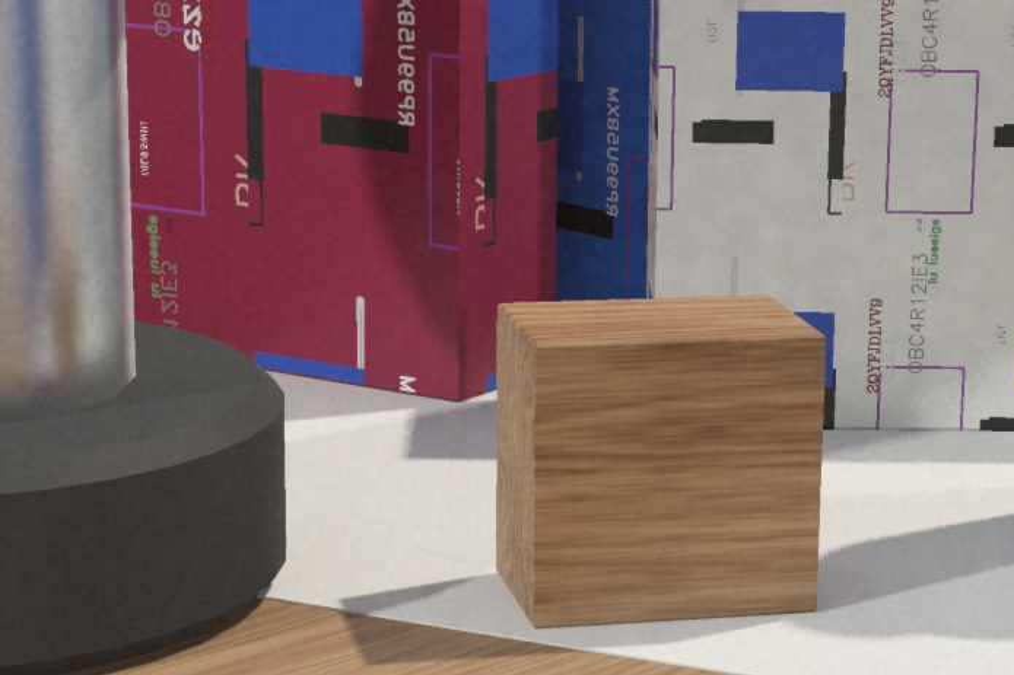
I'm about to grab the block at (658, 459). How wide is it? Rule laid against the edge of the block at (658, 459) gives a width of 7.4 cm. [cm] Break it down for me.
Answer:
Physical size = 7.4 cm, as given
No estimate is needed, so the answer is 7.4 cm.
